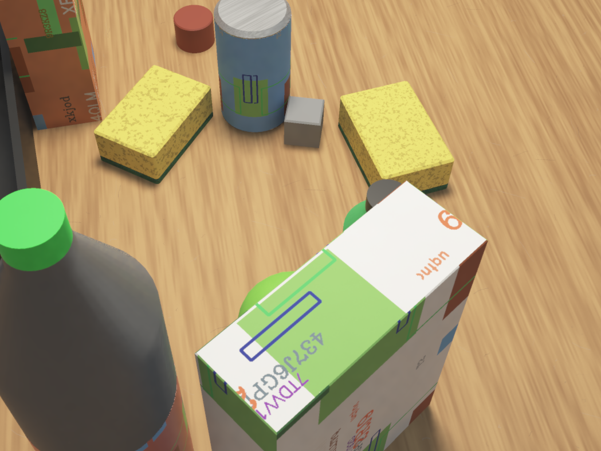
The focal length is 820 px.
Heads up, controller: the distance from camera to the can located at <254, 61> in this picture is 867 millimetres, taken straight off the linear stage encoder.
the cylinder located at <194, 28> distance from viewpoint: 1011 millimetres
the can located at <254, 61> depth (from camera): 867 millimetres
